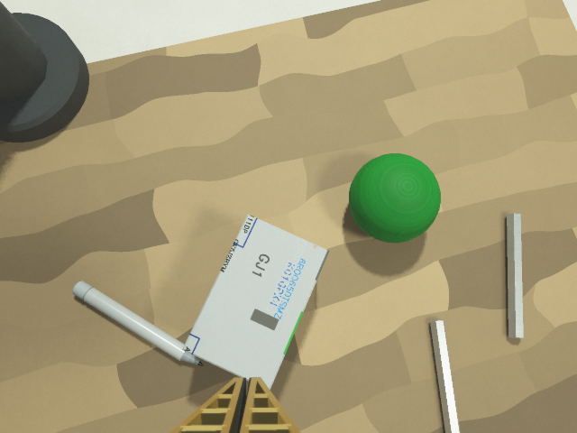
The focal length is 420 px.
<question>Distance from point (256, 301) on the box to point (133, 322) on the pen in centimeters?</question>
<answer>9.2 cm</answer>
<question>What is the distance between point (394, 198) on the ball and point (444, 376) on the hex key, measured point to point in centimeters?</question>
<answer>12.1 cm</answer>
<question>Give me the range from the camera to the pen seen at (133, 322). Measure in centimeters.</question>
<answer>26.4 cm</answer>
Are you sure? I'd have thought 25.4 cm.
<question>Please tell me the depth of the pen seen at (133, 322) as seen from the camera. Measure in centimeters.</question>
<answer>26.4 cm</answer>
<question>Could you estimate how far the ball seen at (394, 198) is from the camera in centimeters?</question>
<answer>24.2 cm</answer>
